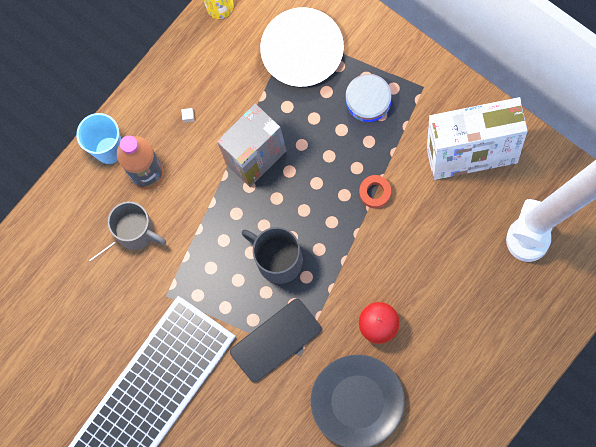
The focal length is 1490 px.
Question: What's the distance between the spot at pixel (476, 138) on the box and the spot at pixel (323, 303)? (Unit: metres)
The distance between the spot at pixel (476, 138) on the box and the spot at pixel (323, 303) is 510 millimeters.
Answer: 0.51 meters.

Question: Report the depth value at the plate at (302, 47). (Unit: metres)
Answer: 3.39 meters.

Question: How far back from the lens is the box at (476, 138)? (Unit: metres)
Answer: 3.06 meters.

